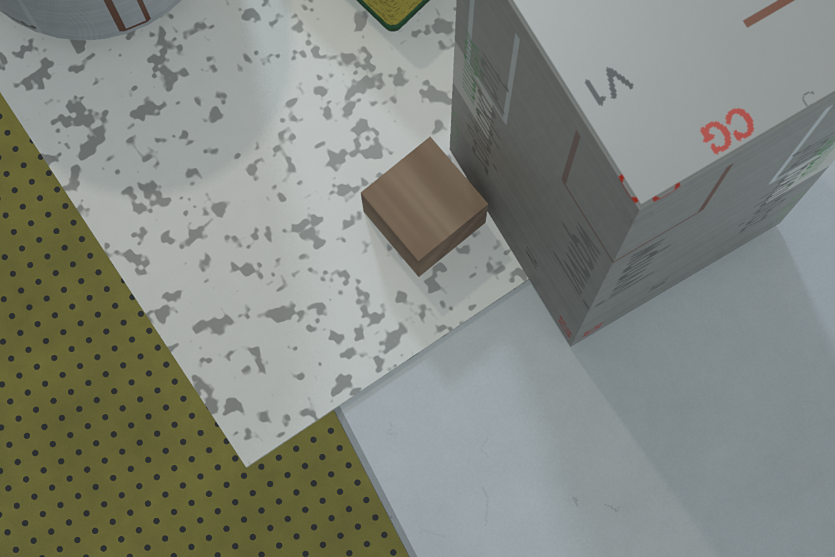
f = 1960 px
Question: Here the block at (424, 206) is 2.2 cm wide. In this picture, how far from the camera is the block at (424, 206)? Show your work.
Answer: Actual size ≈ 2.2 cm (as stated)
Endpoints: (386, 238), (463, 174)
Apparent size = √((463 − 386)² + (238 − 174)²) = 100 px
Depth = focal length × actual size / apparent size = 1960 × 2.2 / 100 = 43.1 cm
